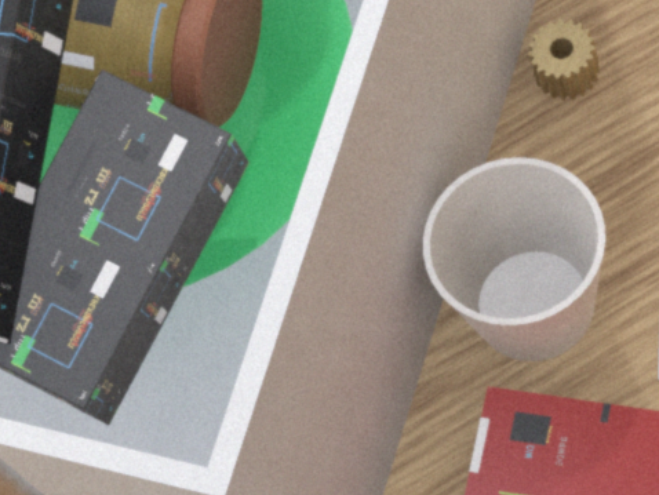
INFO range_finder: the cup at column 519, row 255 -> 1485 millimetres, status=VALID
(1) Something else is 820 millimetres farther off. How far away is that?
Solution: 2305 millimetres
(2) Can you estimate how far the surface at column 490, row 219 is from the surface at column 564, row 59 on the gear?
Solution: 115 millimetres
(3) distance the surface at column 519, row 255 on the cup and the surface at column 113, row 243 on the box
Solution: 259 millimetres
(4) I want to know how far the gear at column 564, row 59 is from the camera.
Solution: 1503 millimetres
